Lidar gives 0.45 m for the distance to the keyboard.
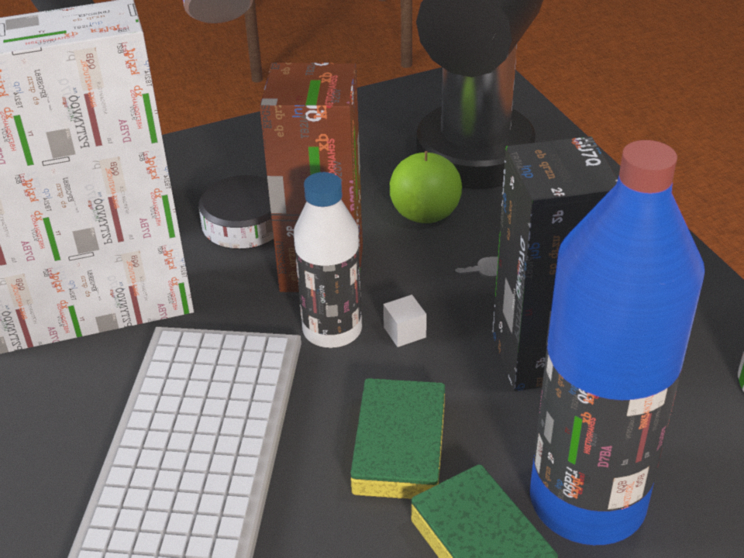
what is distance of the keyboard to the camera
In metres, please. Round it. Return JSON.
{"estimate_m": 0.45}
